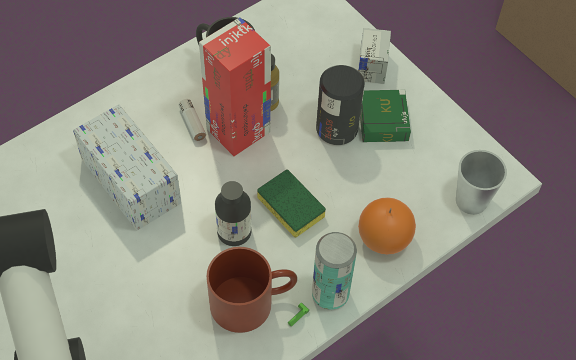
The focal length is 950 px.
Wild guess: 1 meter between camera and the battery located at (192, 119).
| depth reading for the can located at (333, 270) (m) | 1.2 |
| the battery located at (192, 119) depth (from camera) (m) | 1.5 |
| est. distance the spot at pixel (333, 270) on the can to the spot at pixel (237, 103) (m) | 0.3 |
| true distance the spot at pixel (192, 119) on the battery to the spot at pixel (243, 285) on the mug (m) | 0.3 |
